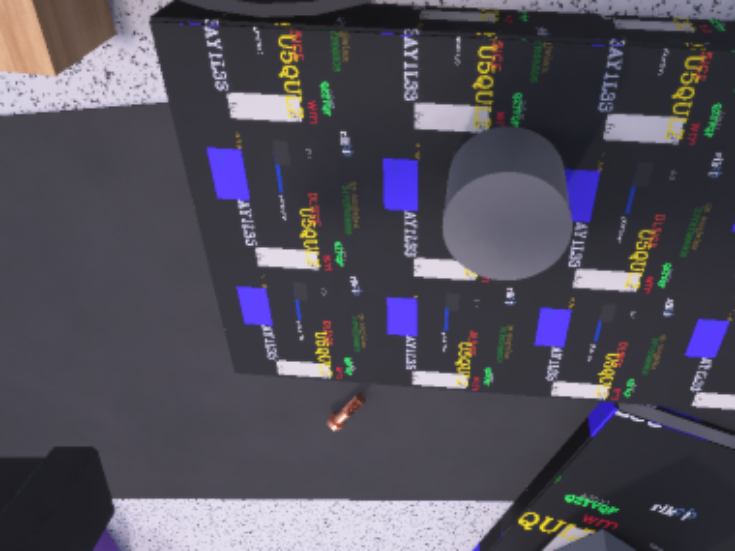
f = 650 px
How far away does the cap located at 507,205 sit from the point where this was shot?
roughly 16.1 cm
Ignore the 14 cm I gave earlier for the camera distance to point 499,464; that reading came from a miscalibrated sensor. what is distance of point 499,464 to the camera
roughly 30.2 cm
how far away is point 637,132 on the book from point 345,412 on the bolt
roughly 17.4 cm
